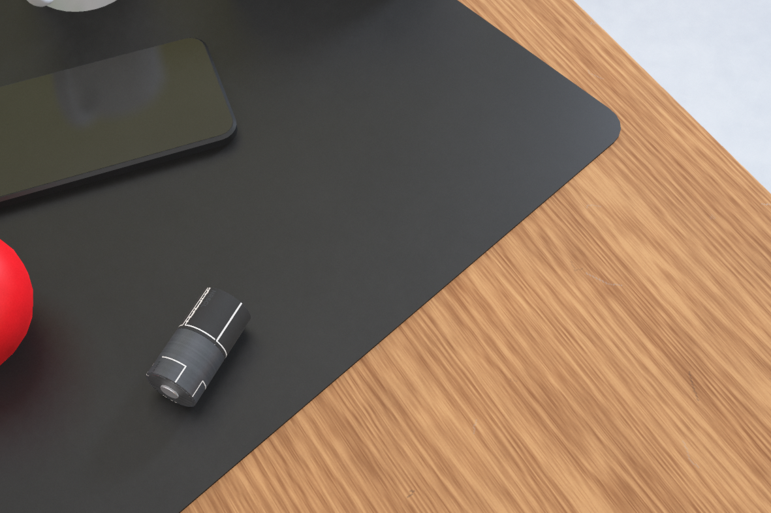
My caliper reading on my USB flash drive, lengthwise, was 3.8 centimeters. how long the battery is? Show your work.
Depth ≈ 49.0 cm
Opposite edges: (165, 396), (232, 296)
Apparent size = √((232 - 165)² + (396 - 296)²) = 120 px
Focal length ≈ 1080 px
True size = depth × apparent size / focal length = 49.0 × 120 / 1080 = 5.4 cm
